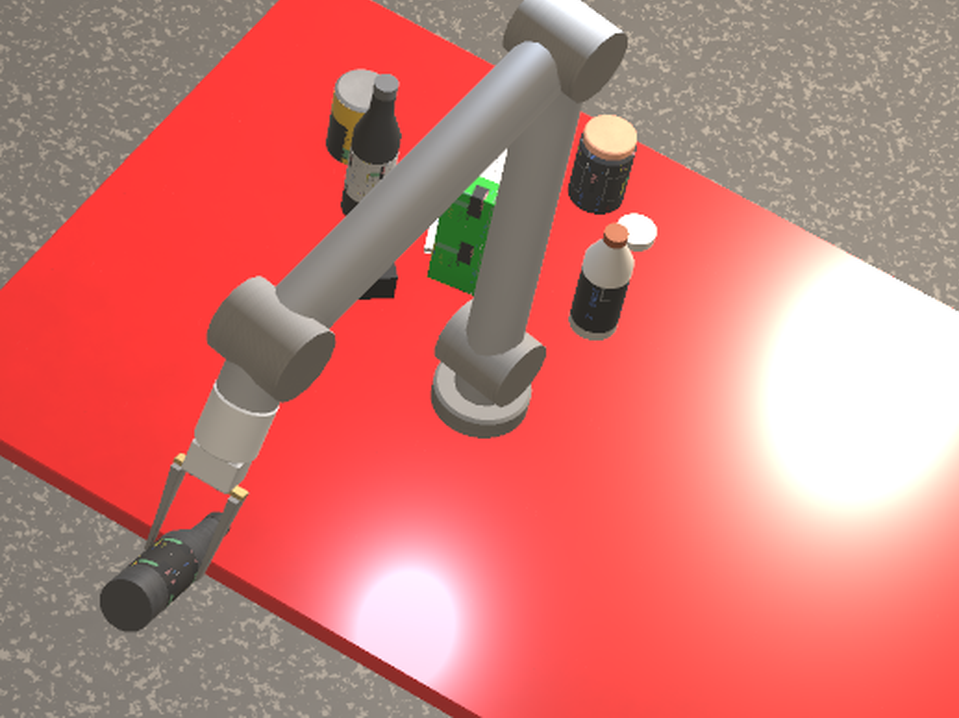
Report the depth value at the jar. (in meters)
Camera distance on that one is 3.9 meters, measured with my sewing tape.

3.9 meters

